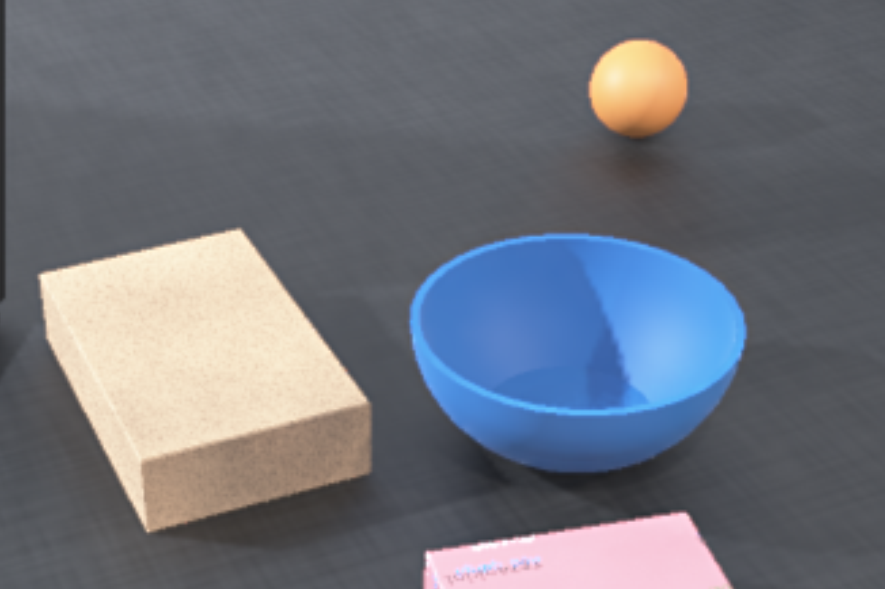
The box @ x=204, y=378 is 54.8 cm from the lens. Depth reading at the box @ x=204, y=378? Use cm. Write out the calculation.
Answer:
Depth = 54.8 cm (your figure)
Answer: 54.8 cm
